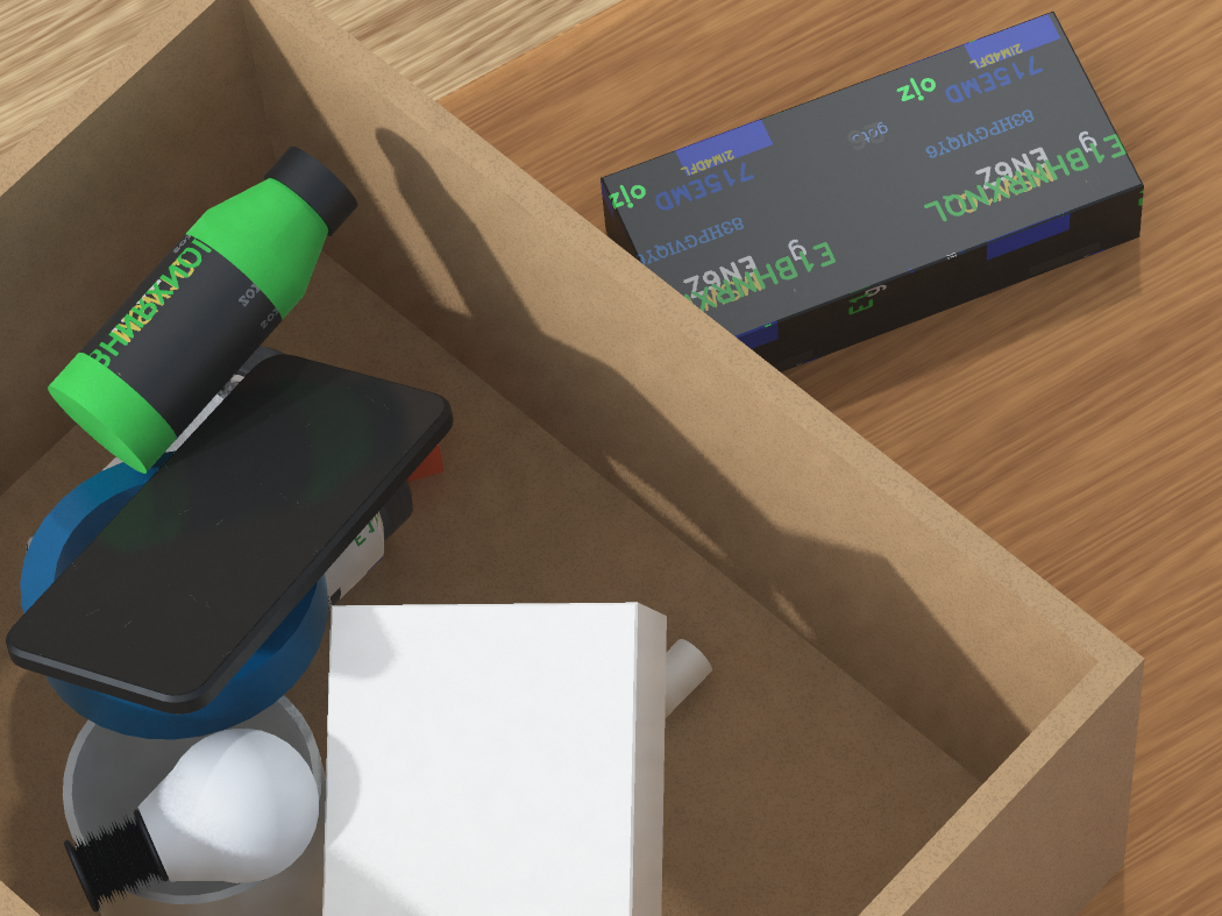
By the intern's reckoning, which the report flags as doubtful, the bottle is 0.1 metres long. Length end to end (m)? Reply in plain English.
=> The overall length of the bottle works out to 0.12 metres.
